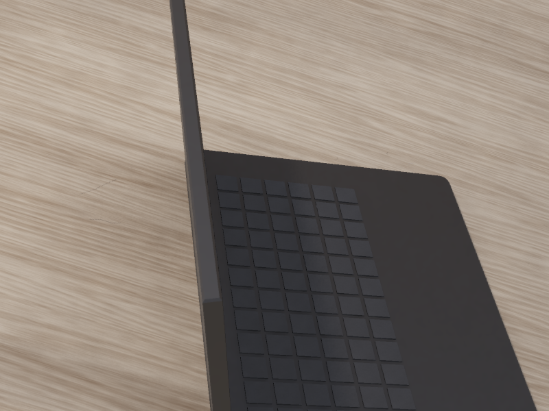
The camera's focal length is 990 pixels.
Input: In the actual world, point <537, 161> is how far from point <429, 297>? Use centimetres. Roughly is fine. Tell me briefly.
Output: About 25 centimeters apart.
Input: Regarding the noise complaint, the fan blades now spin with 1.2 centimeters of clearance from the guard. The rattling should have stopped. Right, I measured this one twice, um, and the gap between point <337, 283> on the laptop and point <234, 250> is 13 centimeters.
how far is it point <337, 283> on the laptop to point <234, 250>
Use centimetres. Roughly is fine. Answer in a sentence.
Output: I'll go with the given 13 centimeters.
